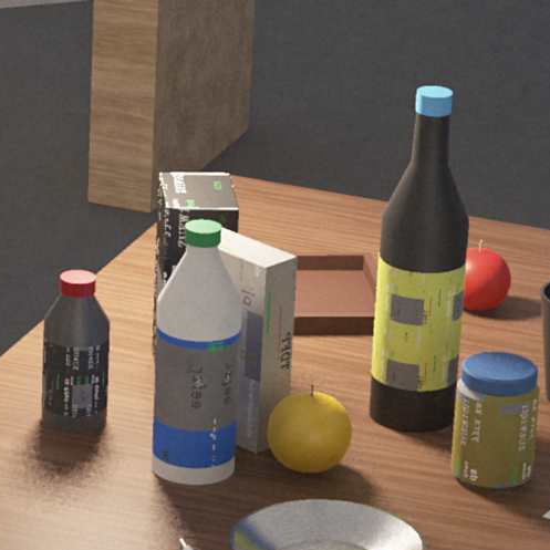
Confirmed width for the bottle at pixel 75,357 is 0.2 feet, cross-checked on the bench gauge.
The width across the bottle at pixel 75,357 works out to 0.2 feet.
